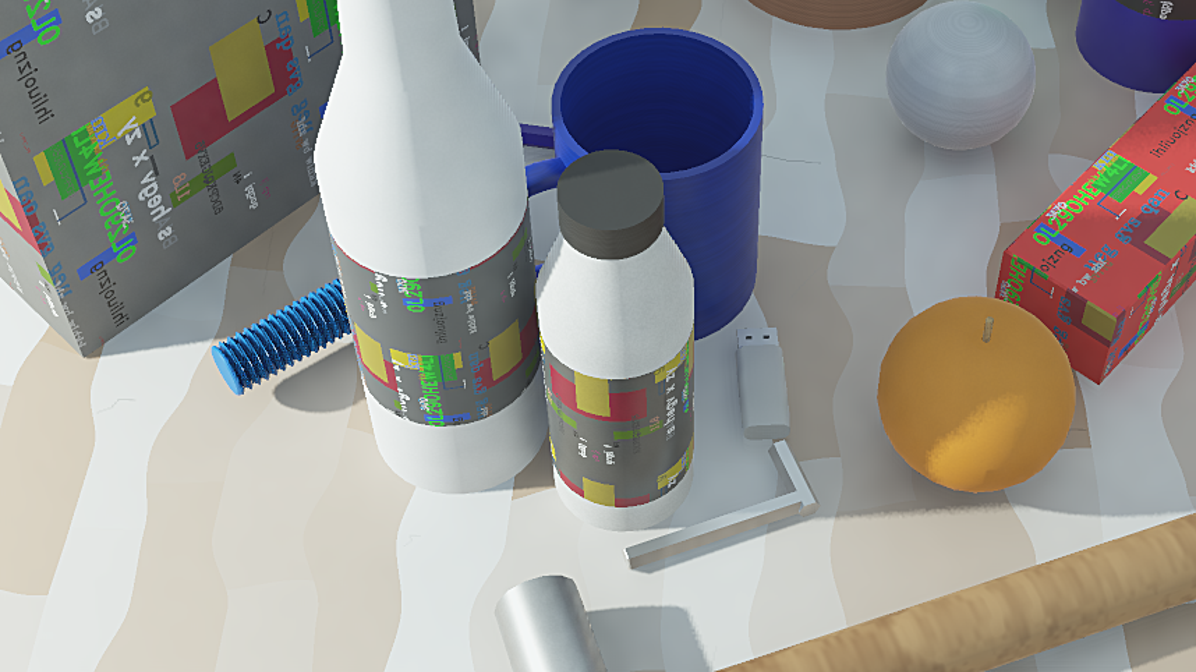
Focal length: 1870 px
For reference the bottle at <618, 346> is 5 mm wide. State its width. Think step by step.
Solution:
5 mm can't be right, so I'll go by the picture.
Depth ≈ 55.3 cm
Edge pixels: (541, 340), (693, 340)
Span in the image = 693 - 541 = 152 px
True span = depth · span in the image / focal length = 55.3 · 152 / 1870 = 4.5 cm
